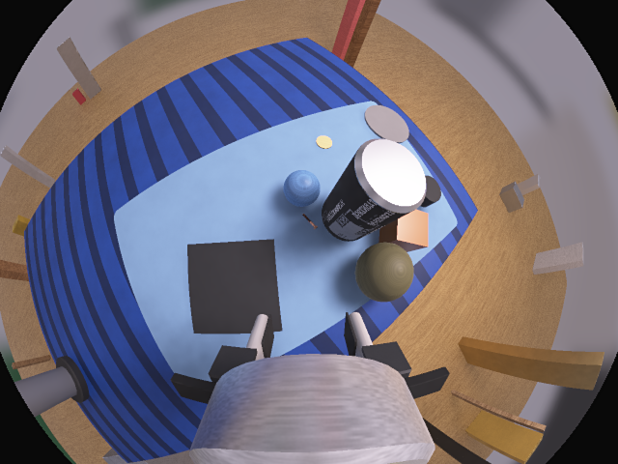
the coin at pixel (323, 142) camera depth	27.8 centimetres.
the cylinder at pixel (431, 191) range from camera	26.4 centimetres.
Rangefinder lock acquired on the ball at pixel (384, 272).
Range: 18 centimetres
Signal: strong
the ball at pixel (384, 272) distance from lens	18 centimetres.
